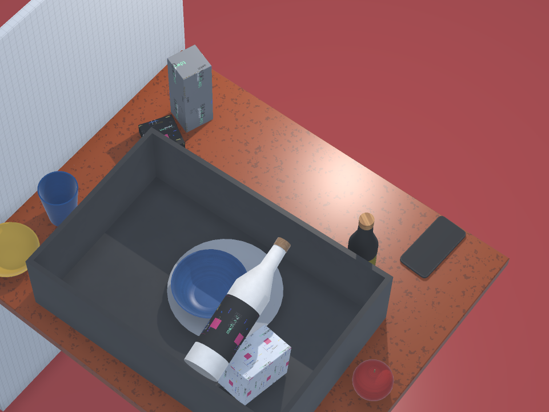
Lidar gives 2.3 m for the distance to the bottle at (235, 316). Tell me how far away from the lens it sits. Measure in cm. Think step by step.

Depth = 230.0 cm, as given
No estimate is needed, so the answer is 230.0 cm.
